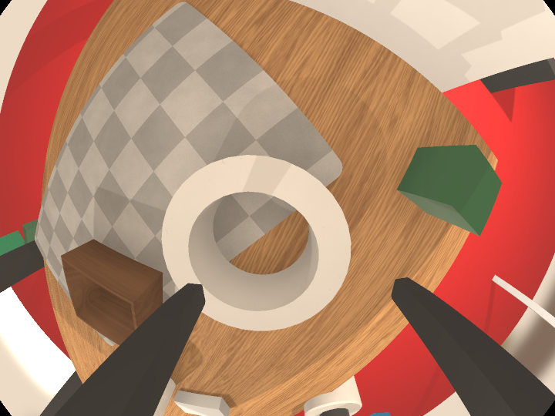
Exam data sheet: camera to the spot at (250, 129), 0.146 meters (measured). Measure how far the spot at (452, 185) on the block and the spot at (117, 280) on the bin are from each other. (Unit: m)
0.255 meters.
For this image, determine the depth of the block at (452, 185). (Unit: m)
0.093 meters.
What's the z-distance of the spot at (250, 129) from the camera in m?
0.146 meters.
